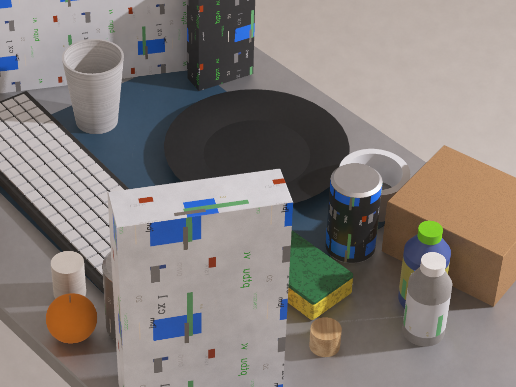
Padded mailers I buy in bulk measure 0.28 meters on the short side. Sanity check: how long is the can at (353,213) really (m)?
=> close to 0.13 meters
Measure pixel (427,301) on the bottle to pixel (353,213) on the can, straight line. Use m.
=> Approximately 0.16 meters.
